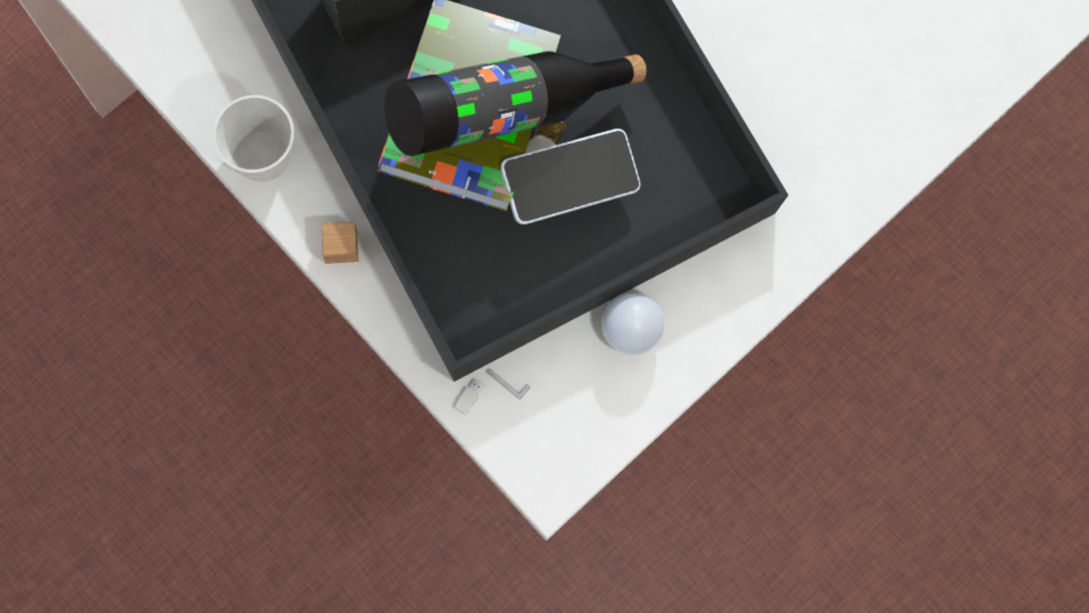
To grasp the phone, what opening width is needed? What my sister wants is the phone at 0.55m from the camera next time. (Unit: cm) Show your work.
Depth ≈ 167.6 cm
Opposite edges: (561, 144), (579, 208)
Size in pixels = √((579 - 561)² + (208 - 144)²) = 66 px
Focal length ≈ 1570 px
Actual size = depth · size in pixels / focal length = 167.6 · 66 / 1570 = 7.0 cm
